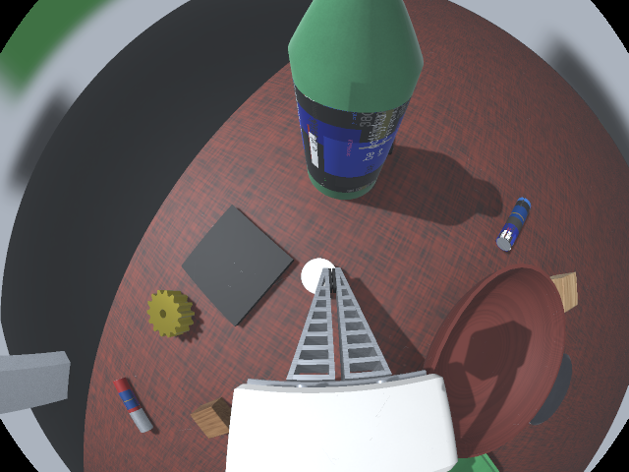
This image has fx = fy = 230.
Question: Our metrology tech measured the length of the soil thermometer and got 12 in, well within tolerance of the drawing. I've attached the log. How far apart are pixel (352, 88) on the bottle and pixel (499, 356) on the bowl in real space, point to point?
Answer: 9.7 in.

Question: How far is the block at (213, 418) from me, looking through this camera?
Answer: 5.1 in.

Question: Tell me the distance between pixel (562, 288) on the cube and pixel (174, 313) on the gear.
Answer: 14.2 in.

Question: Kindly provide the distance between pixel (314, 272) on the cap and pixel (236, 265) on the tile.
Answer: 2.5 in.

